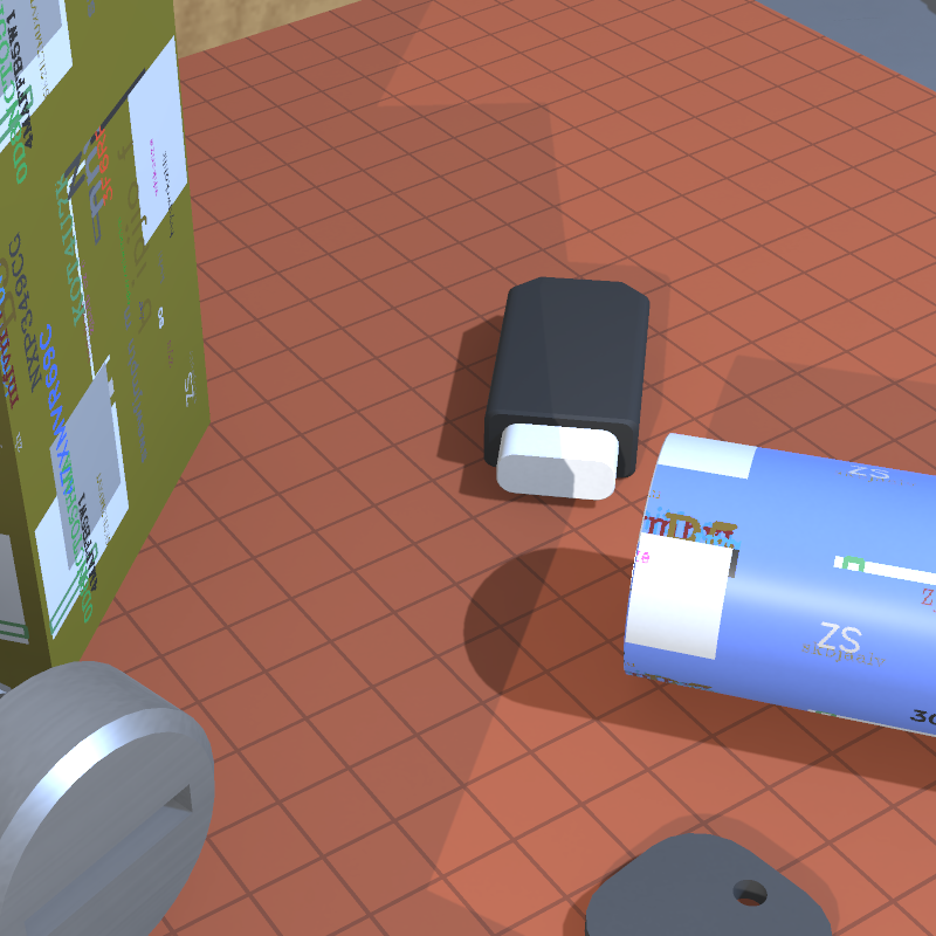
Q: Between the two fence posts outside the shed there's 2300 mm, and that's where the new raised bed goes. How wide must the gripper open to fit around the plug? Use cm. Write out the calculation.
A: Distance ≈ 29.6 cm
Edges: (491, 380), (641, 393)
Apparent size = √((641 - 491)² + (393 - 380)²) = 151 px
Focal length ≈ 1920 px
Physical size = distance × apparent size / focal length = 29.6 × 151 / 1920 = 2.3 cm
